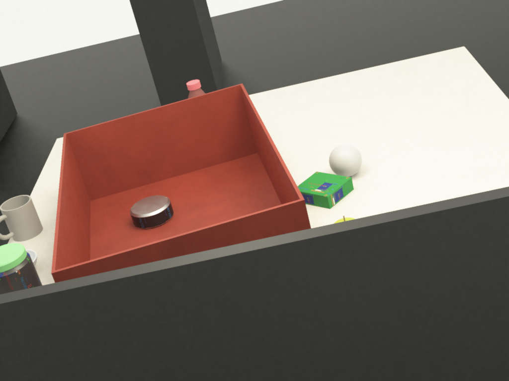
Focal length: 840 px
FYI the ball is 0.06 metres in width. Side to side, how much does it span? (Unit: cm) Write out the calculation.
Actual size: about 6.0 cm (given)
Answer: 6.0 cm
